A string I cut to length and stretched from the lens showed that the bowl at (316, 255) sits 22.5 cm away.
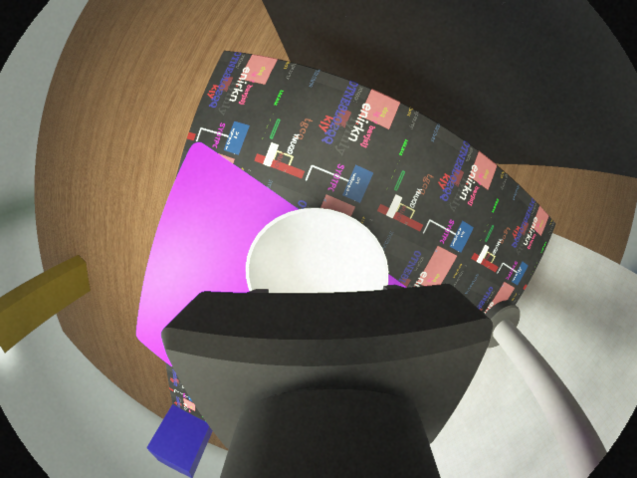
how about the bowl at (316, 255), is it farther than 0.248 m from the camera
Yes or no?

No

